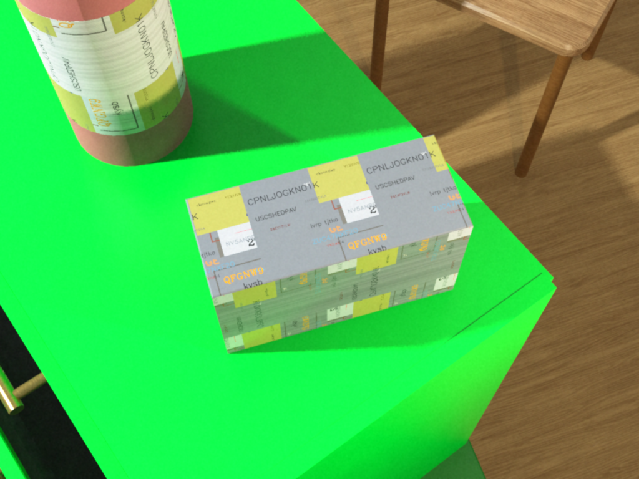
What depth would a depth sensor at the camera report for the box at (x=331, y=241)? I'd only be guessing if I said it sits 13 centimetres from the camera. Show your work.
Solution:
True size ≈ 15.3 cm
Opposite edges: (206, 276), (464, 206)
Size in the image = √((464 - 206)² + (276 - 206)²) = 267 px
Focal length ≈ 890 px
Depth = focal length × true size / size in the image = 890 × 15.3 / 267 = 51.0 cm
